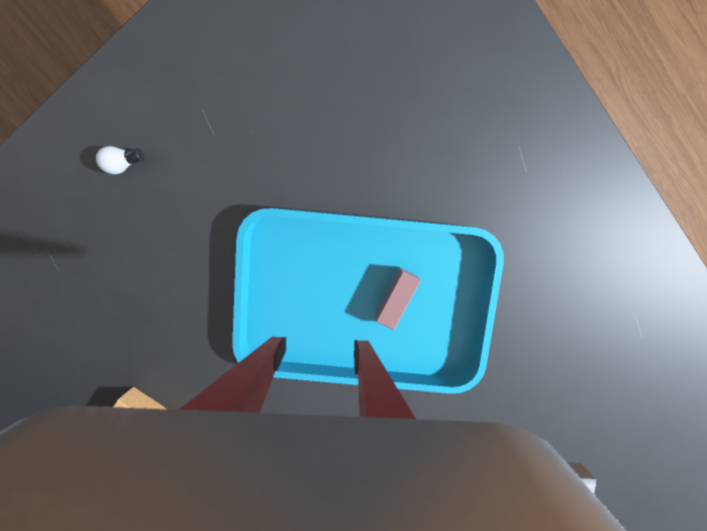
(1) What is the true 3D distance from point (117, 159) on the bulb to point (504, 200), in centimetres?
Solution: Around 35.1 centimetres.
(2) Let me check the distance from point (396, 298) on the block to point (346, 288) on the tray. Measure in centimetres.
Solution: Just about 5.2 centimetres.
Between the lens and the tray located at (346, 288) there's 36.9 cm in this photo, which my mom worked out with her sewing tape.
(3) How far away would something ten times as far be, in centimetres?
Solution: That would be 369 centimetres.
